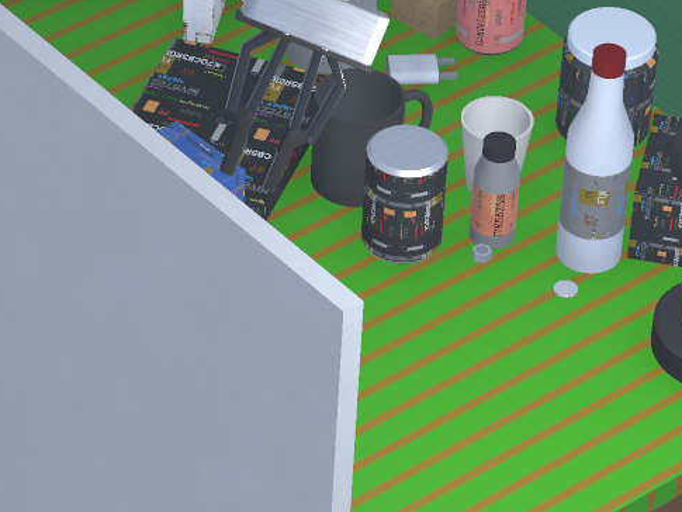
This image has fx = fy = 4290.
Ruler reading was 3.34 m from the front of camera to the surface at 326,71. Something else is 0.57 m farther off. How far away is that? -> 3.91 m.
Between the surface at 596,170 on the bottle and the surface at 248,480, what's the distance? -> Around 0.45 m.
